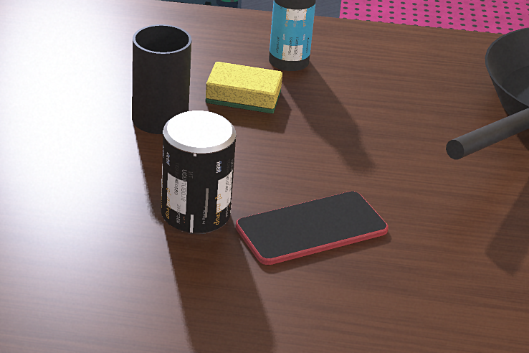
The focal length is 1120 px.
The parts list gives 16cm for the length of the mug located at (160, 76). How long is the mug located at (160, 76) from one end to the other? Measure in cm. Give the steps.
Actual size = 16.0 cm, as given
There's nothing to calculate: the length is 16.0 cm.
